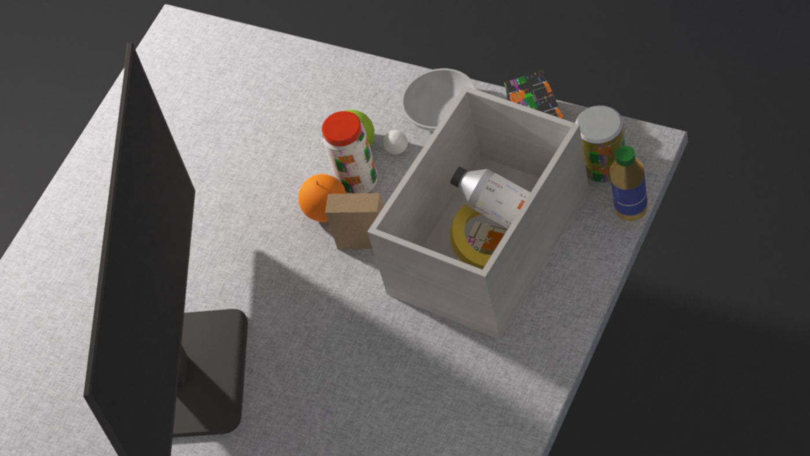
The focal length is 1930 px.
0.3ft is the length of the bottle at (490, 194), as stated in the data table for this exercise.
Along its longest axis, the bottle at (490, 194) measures 0.3ft.
